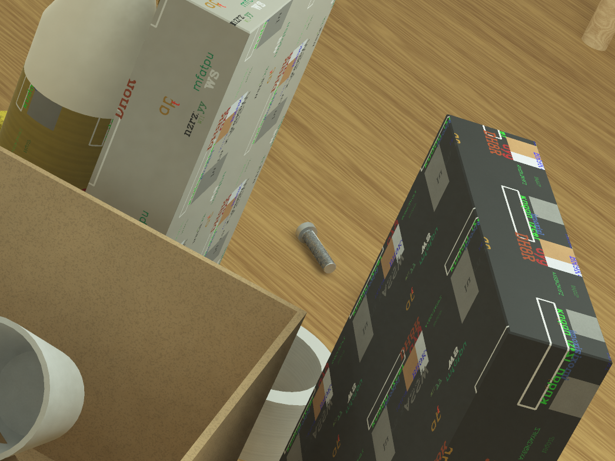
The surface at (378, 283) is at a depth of 1.088 m.
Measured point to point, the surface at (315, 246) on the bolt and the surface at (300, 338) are 0.194 m apart.
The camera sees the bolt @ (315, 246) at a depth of 1.492 m.
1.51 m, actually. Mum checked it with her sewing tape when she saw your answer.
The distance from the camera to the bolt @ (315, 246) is 1.51 m.
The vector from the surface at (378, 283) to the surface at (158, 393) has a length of 0.149 m.
